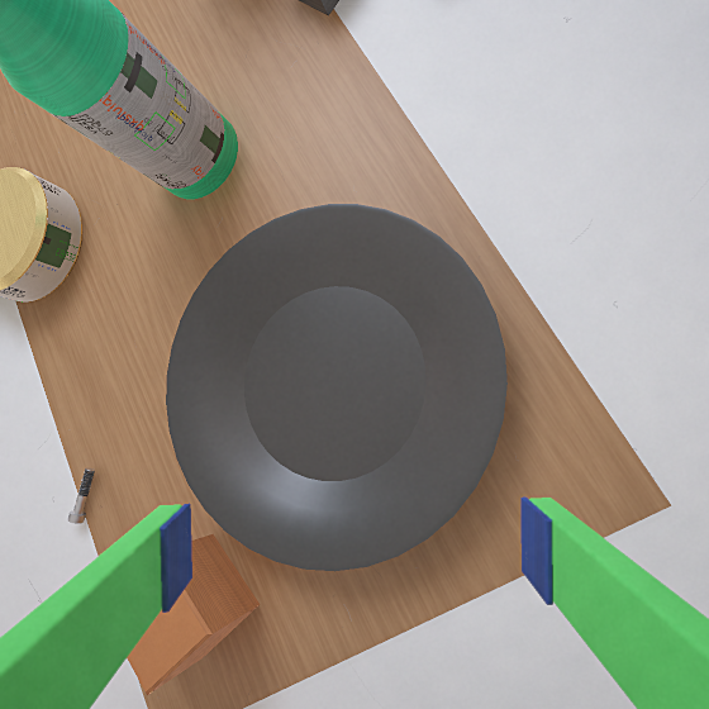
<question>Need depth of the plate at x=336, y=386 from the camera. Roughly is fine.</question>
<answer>27 centimeters</answer>
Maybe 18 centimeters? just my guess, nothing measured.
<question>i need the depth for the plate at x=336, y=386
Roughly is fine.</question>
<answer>27 centimeters</answer>
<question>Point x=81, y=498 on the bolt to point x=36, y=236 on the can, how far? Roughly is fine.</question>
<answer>16 centimeters</answer>
